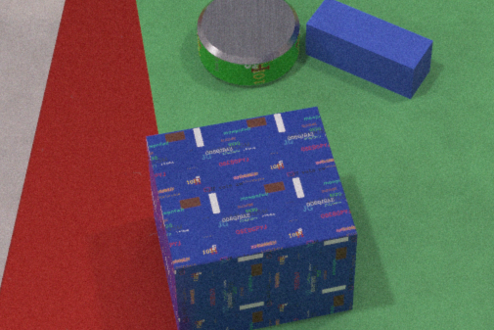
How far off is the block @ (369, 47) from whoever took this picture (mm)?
1250

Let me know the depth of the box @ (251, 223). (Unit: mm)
1058

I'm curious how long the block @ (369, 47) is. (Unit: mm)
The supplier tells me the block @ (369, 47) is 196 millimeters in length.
196

